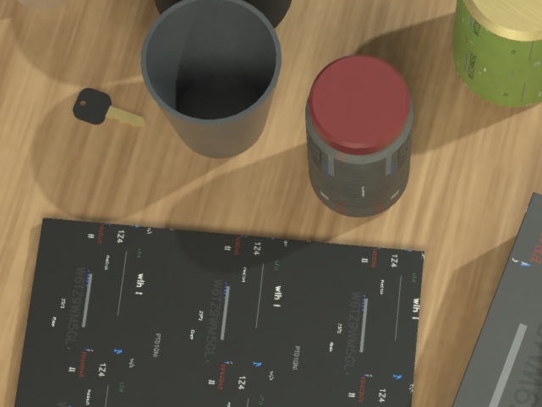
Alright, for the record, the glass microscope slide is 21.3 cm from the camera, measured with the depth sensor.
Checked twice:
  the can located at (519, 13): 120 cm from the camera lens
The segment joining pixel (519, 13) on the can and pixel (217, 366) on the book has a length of 26.7 cm.
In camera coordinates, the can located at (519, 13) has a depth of 120 cm.
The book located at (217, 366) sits 124.5 cm from the camera.
